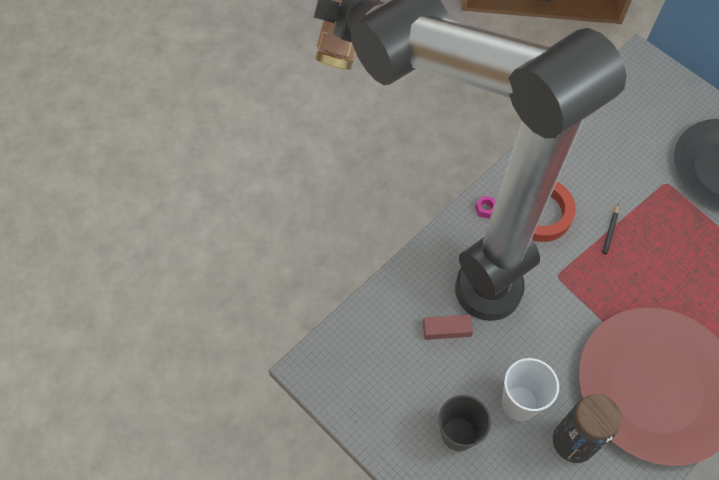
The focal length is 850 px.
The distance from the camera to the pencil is 1397 millimetres.
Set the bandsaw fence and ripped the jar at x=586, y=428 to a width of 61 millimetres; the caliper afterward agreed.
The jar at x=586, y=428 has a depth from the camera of 1117 millimetres.
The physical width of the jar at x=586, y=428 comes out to 61 millimetres.
